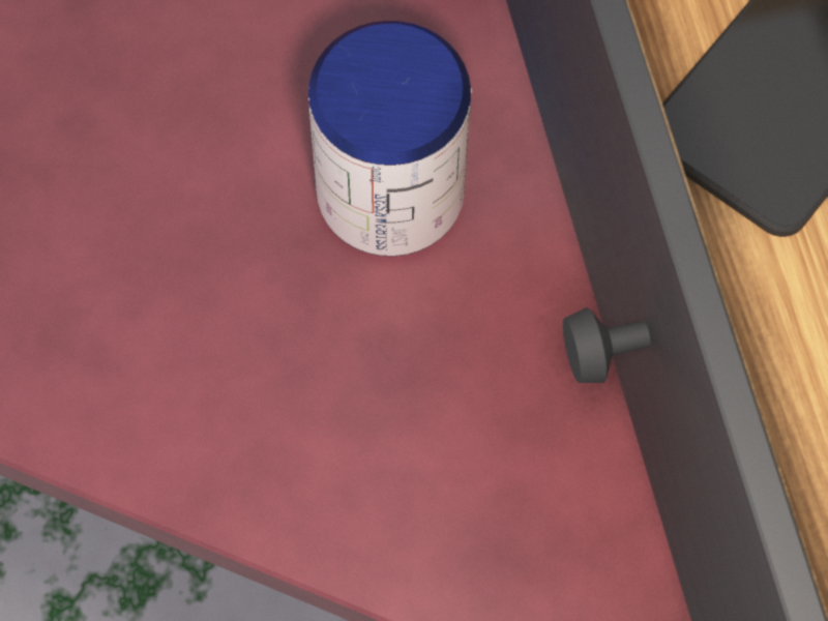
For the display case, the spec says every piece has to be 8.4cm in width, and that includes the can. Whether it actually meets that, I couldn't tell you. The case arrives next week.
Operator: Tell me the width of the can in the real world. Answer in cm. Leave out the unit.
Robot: 7.1
